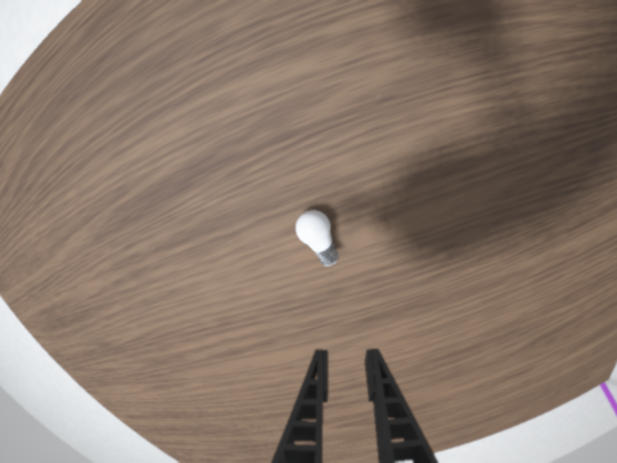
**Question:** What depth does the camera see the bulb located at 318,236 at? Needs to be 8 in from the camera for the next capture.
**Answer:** 7 in

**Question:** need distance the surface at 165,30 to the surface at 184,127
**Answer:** 2 in

